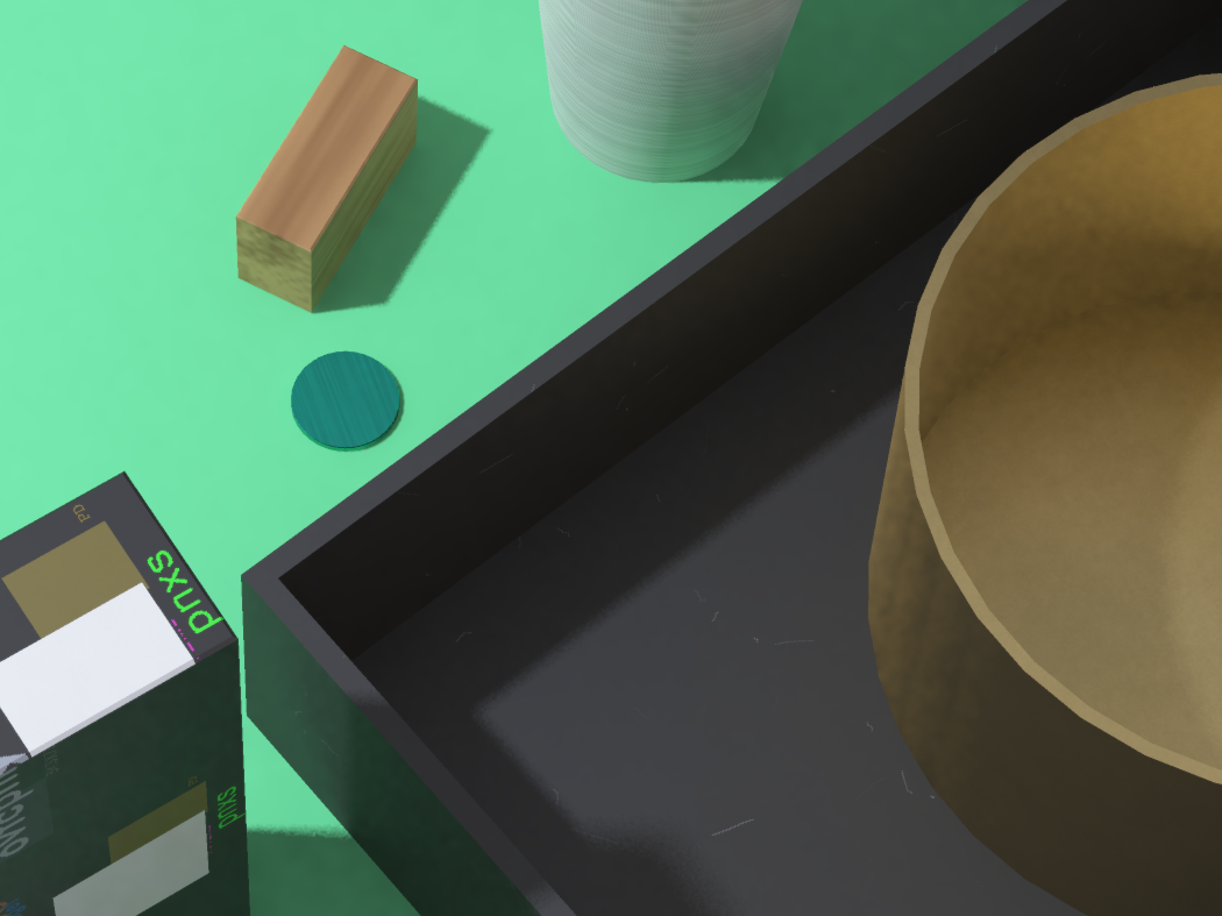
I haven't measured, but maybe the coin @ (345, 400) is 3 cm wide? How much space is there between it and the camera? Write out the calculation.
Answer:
Actual span ≈ 2.5 cm
Edges: (291, 401), (399, 401)
Apparent span = 399 - 291 = 108 px
Focal length ≈ 4600 px
Depth = focal length · actual span / apparent span = 4600 · 2.5 / 108 = 106.5 cm
